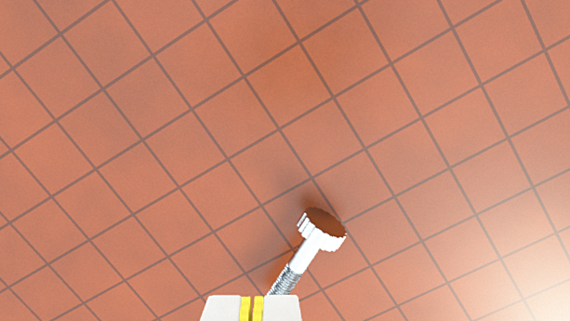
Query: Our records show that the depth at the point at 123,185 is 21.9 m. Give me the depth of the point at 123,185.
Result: 21.9 m can't be right. It looks like about 21.9 cm.
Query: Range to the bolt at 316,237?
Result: 20.3 cm
